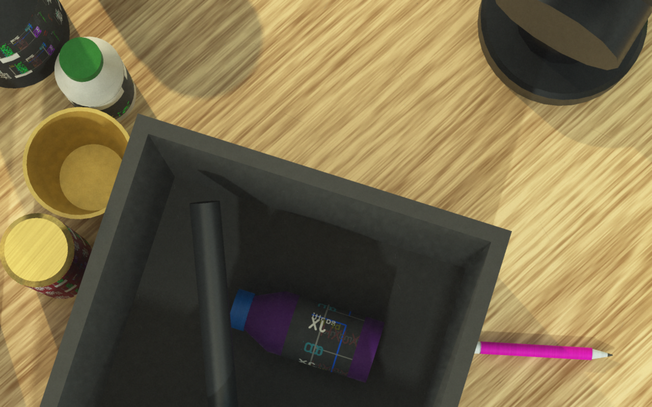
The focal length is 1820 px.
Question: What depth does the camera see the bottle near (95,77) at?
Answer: 129.8 cm

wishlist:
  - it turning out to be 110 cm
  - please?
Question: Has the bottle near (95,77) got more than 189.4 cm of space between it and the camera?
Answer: nope

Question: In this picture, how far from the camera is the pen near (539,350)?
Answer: 139.9 cm

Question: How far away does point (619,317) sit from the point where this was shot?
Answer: 141.2 cm

